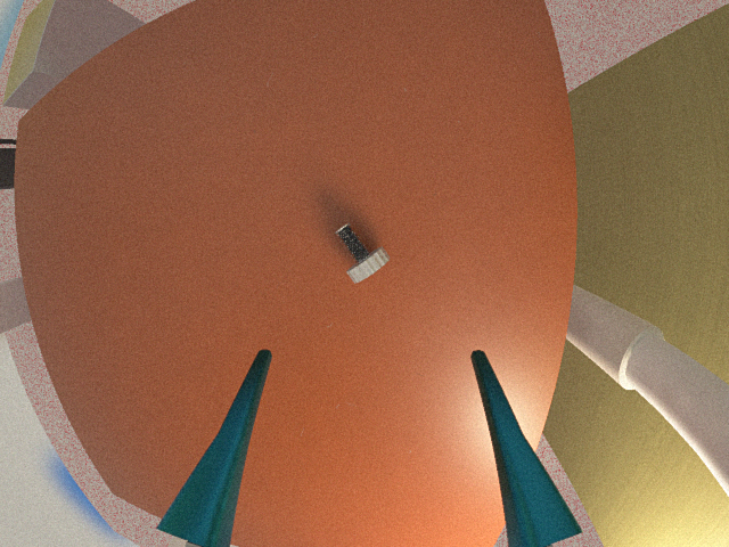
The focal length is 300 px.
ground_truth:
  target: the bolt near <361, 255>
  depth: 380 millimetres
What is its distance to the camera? 380 millimetres
